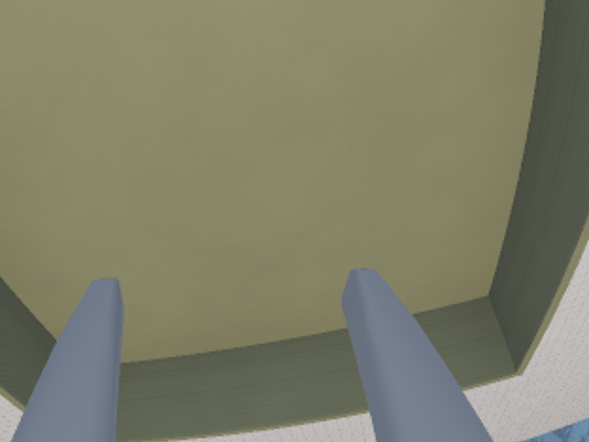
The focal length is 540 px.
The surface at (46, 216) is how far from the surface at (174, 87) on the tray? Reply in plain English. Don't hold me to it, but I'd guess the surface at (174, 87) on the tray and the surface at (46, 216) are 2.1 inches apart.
The segment joining the surface at (174, 87) on the tray and the surface at (46, 216) has a length of 2.9 inches.
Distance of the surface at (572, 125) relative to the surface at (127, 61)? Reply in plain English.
In the real scene, the surface at (127, 61) and the surface at (572, 125) are separated by 5.4 inches, point to point.
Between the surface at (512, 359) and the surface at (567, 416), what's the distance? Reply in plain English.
The 3D distance between the surface at (512, 359) and the surface at (567, 416) comes to 13.7 inches.
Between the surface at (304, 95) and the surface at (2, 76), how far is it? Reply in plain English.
Between the surface at (2, 76) and the surface at (304, 95), the distance is 3.6 inches.
